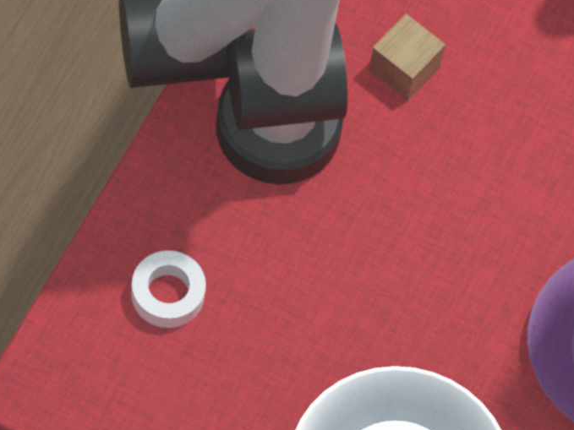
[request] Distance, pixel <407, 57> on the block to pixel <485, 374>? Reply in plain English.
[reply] I get 0.26 metres.
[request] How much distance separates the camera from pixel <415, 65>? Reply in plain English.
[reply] Looks like 2.74 metres.
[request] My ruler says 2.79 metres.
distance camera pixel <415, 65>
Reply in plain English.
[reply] That's 2.79 metres.
